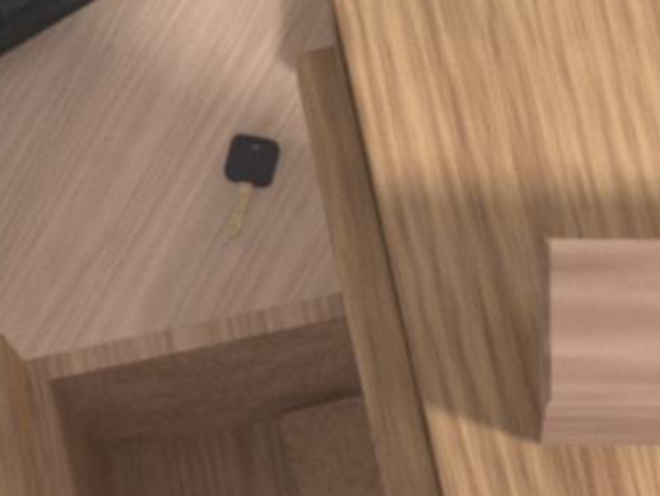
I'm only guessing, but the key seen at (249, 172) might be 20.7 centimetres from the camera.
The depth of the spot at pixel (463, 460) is 46.2 centimetres.
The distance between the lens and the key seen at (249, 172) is 102.4 centimetres.
